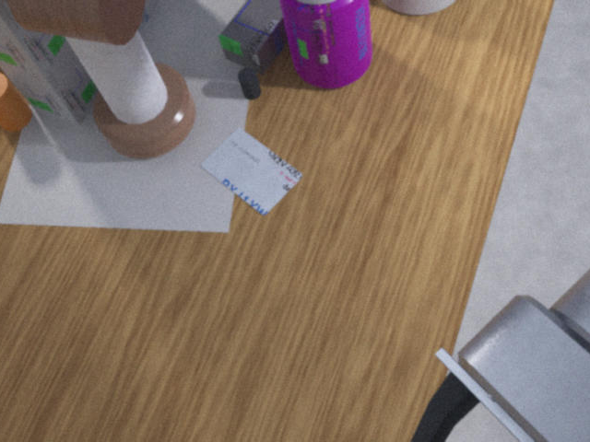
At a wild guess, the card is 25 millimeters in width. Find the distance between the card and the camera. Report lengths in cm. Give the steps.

Real size ≈ 5.3 cm
Opposite edges: (234, 191), (268, 149)
Size in pixels = √((268 − 234)² + (191 − 149)²) = 54 px
Focal length ≈ 750 px
Depth = focal length × real size / size in pixels = 750 × 5.3 / 54 = 73.6 cm
